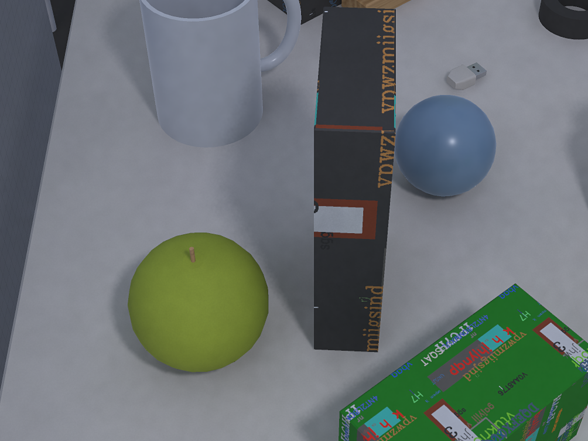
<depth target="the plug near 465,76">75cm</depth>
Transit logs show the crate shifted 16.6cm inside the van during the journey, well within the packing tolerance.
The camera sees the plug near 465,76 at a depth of 75cm.
